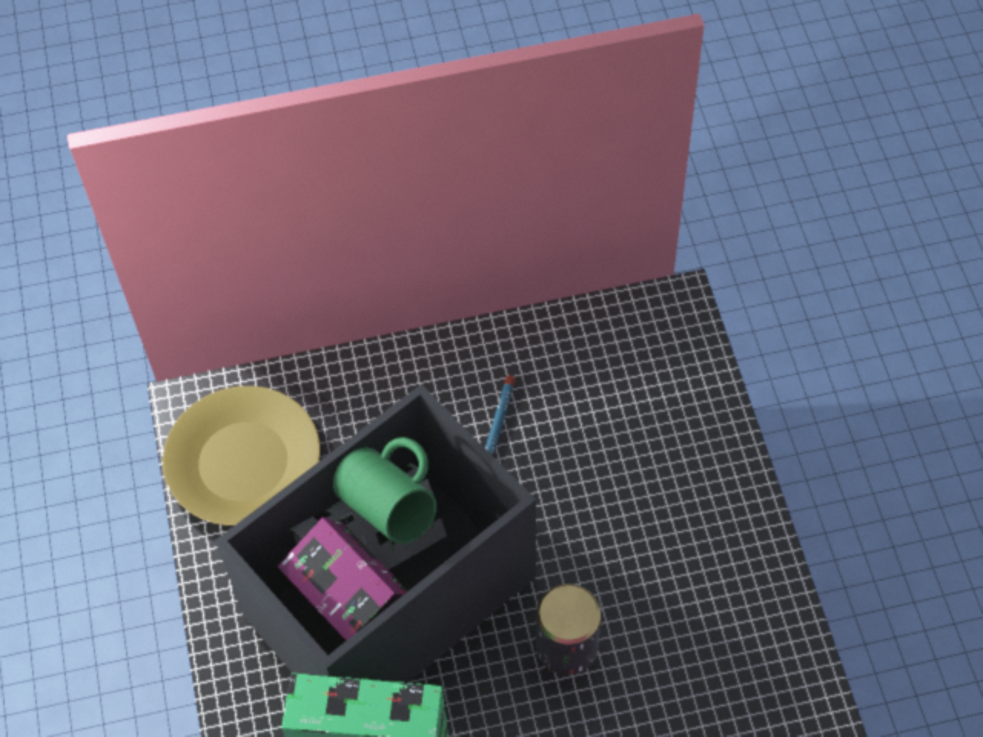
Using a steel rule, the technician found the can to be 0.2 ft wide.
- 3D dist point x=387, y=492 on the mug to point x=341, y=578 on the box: 0.3 ft
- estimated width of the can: 0.2 ft
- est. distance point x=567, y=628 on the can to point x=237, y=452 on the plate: 1.5 ft
